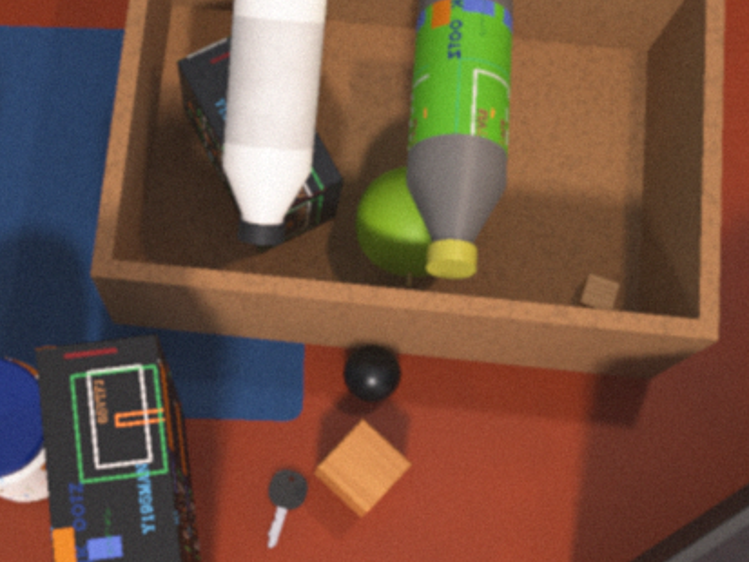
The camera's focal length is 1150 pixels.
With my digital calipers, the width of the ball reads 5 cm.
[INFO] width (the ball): 5 cm
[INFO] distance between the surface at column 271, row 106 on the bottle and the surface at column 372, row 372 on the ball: 25.7 cm
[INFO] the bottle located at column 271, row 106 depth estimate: 91.3 cm
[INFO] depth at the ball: 102.3 cm
